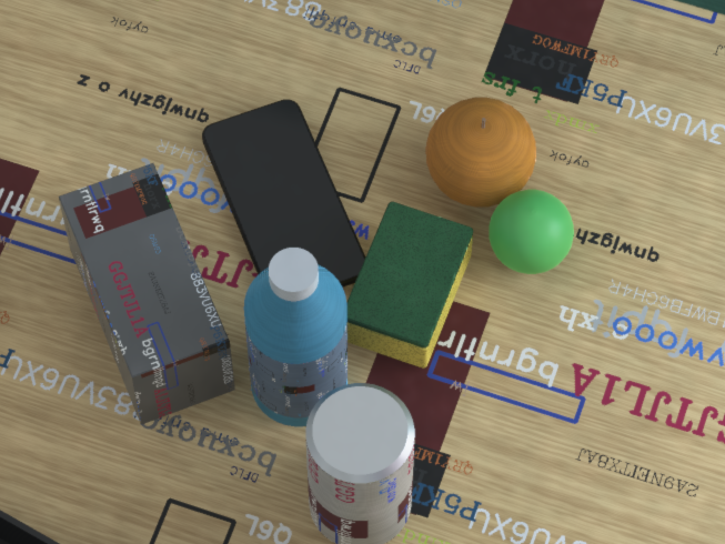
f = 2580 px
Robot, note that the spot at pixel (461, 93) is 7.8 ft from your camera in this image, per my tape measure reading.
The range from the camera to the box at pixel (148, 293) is 7.1 ft.
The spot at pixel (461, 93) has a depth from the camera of 7.8 ft.
